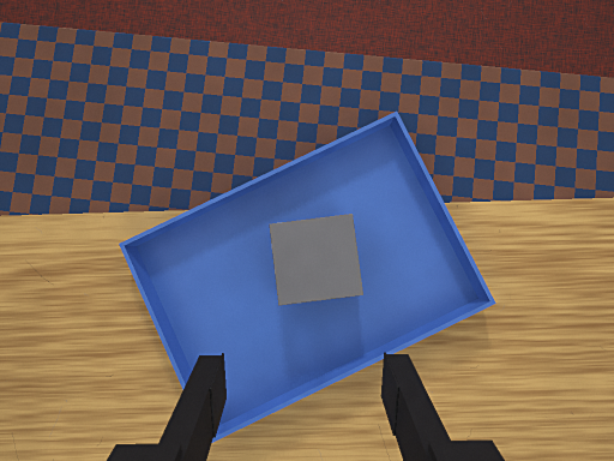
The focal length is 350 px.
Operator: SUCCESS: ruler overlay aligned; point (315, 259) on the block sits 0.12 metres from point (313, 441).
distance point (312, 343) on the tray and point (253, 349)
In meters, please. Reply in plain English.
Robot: Straight line: 0.038 metres.
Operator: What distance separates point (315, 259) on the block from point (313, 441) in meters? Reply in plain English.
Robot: Straight line: 0.12 metres.
